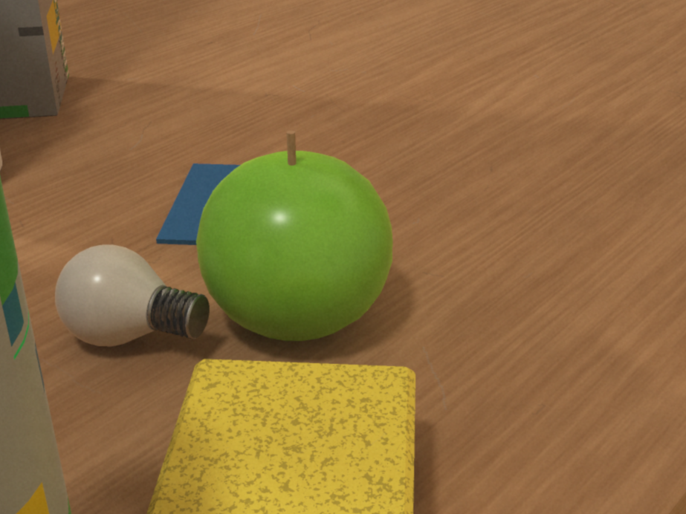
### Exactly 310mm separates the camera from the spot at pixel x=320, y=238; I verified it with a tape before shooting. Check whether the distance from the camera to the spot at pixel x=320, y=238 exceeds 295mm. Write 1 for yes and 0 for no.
1

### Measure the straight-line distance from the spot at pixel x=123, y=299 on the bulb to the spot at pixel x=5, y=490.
149mm

